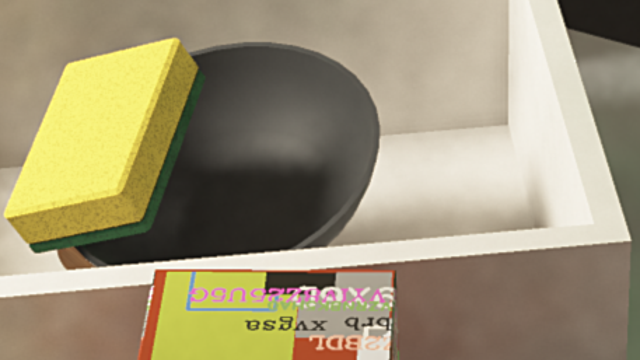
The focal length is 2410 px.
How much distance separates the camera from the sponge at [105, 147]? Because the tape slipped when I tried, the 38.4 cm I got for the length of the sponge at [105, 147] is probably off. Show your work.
True size ≈ 10.4 cm
Opposite edges: (66, 246), (152, 44)
Size in pixels = √((152 - 66)² + (246 - 44)²) = 220 px
Depth = focal length · true size / size in pixels = 2410 · 10.4 / 220 = 113.9 cm
